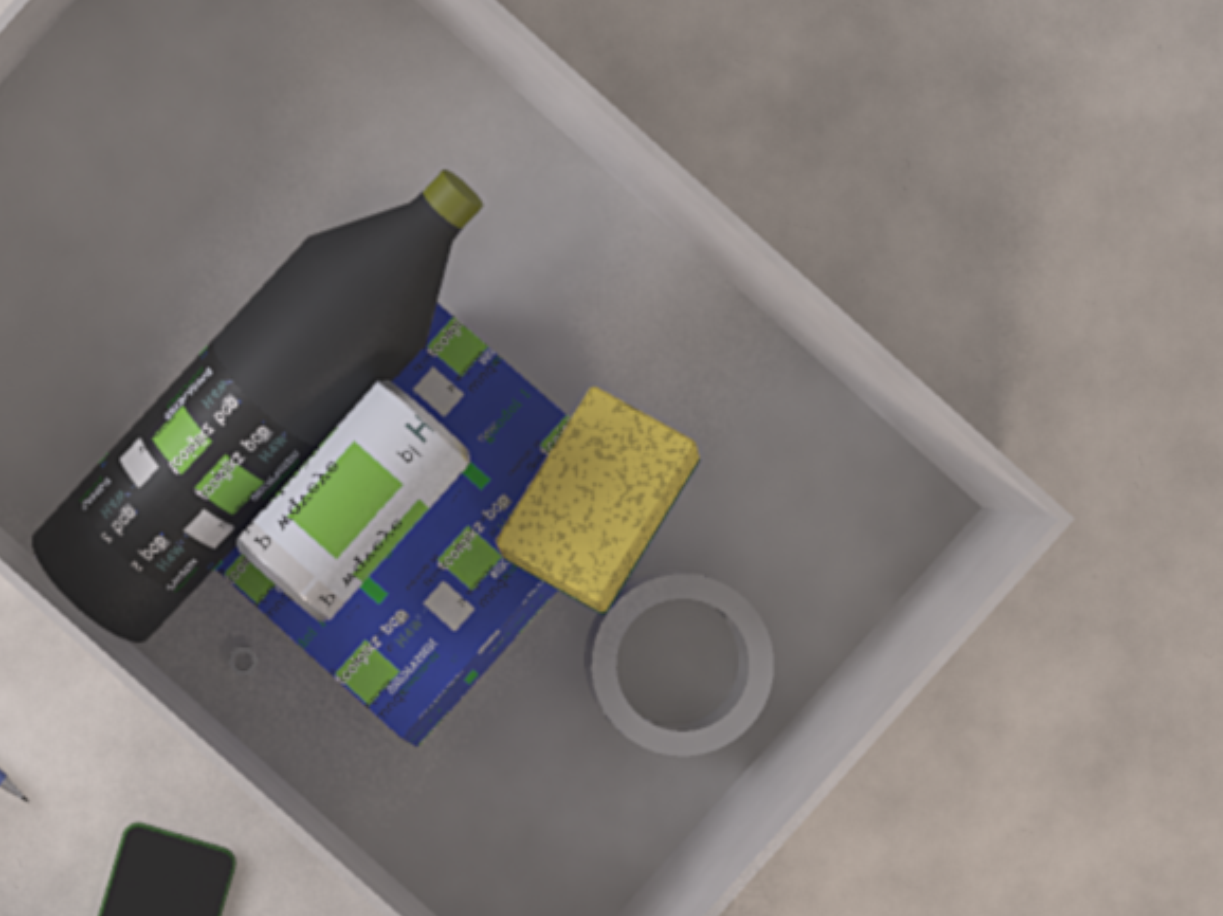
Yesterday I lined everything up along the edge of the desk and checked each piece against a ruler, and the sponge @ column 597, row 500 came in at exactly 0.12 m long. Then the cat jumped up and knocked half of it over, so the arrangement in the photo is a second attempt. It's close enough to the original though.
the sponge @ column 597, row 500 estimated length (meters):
0.12
